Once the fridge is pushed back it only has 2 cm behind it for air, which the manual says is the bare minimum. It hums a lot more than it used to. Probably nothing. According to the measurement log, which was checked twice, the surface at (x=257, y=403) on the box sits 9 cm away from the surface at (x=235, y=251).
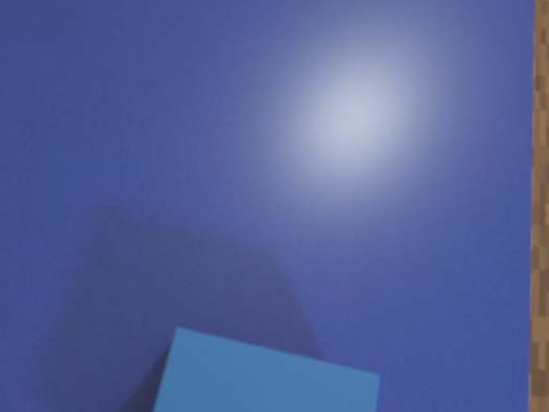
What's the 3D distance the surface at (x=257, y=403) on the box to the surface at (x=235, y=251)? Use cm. 9 centimetres
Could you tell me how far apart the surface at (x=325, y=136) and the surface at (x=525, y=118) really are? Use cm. 14 centimetres
